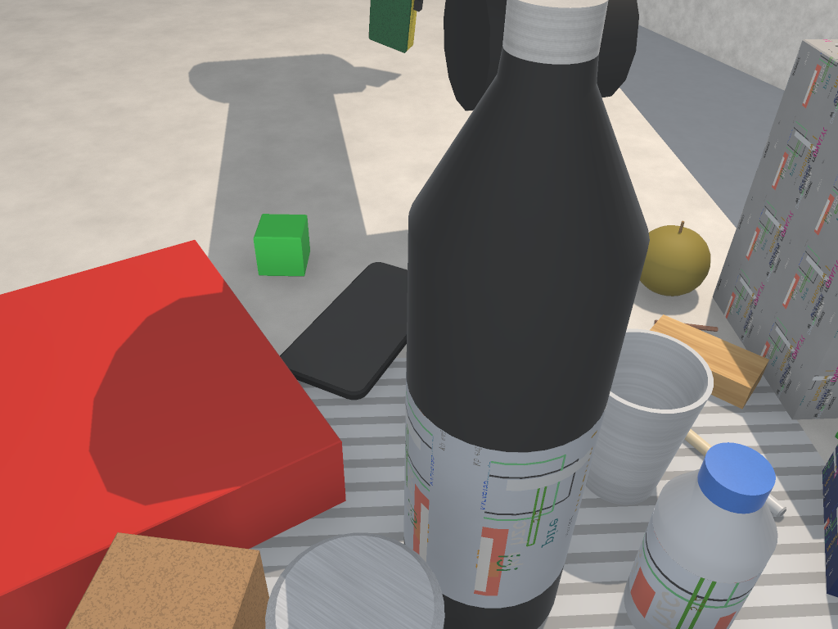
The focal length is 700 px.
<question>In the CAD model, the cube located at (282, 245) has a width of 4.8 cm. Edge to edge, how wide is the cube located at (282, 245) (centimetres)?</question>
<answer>4.8 cm</answer>
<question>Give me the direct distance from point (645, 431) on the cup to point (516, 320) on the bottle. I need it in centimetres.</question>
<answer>19.2 cm</answer>
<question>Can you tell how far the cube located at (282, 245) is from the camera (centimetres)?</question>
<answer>60.8 cm from the camera.</answer>
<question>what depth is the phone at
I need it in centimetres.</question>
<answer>The depth is 55.5 cm.</answer>
